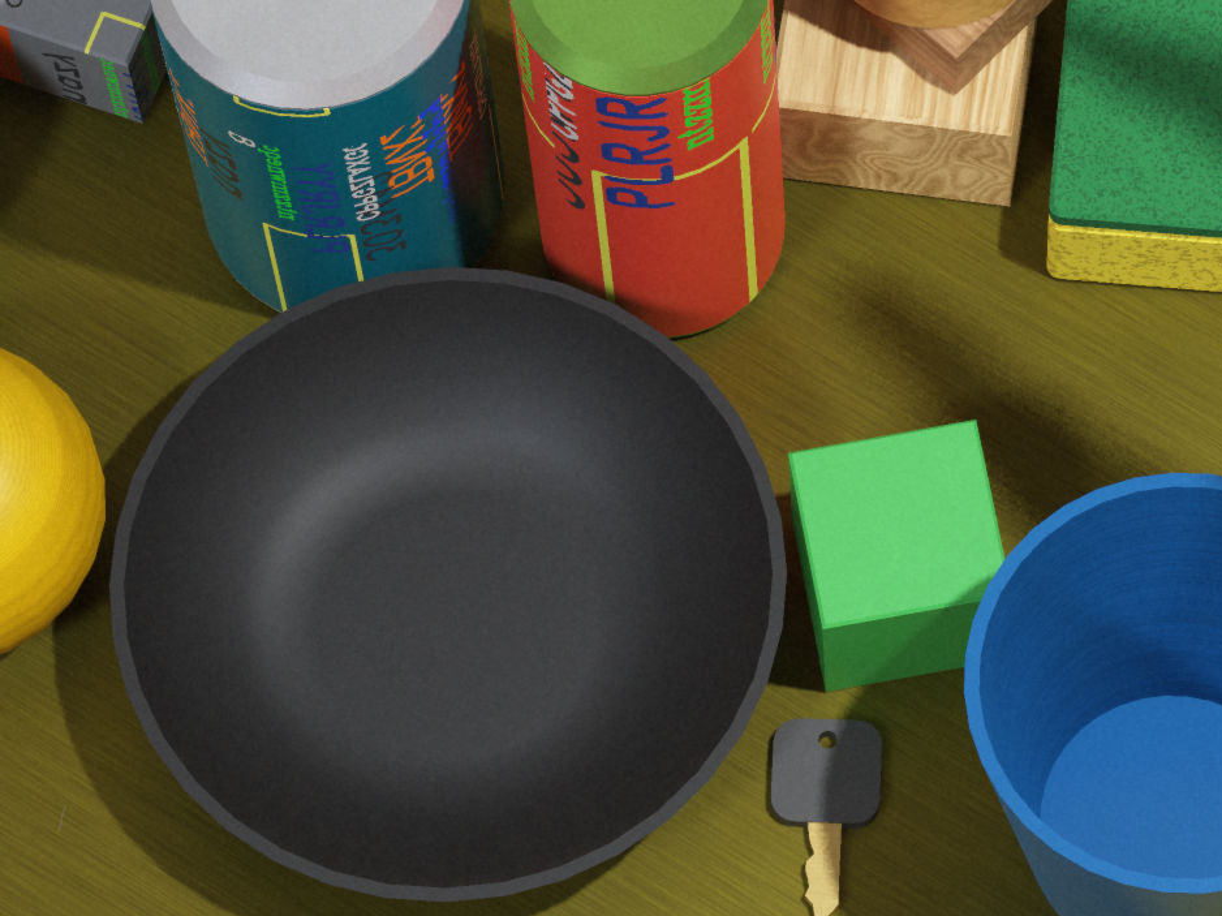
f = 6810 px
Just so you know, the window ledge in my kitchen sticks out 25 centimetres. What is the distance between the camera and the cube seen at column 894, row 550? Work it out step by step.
Actual span ~ 4.2 cm
Endpoints: (802, 573), (1000, 537)
Apparent span = sqrt((1000 - 802)**2 + (573 - 537)**2) = 201 px
Depth = focal length * actual span / apparent span = 6810 * 4.2 / 201 = 142.3 cm
